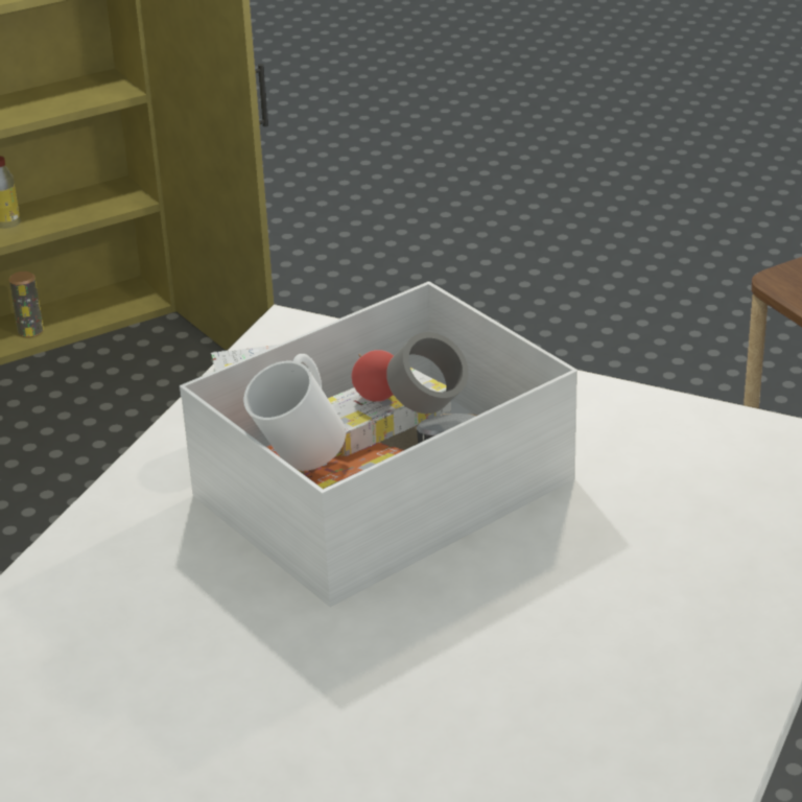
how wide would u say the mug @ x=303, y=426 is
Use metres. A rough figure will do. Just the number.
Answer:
0.1
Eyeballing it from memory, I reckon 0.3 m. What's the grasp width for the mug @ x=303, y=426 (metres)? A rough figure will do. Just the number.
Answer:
0.1
